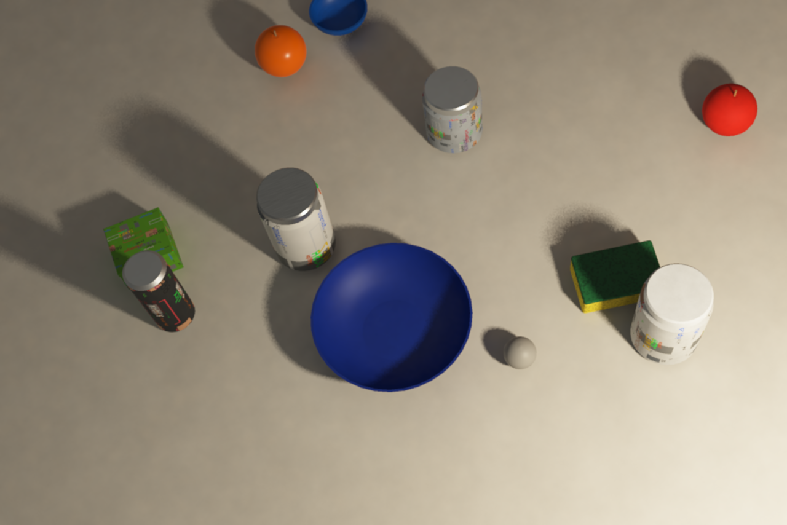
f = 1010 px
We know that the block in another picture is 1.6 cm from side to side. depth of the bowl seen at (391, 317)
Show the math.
Real span ≈ 19.7 cm
Endpoints: (310, 317), (471, 317)
Apparent span = 471 - 310 = 161 px
Distance from the camera = focal length * real span / apparent span = 1010 * 19.7 / 161 = 123.6 cm
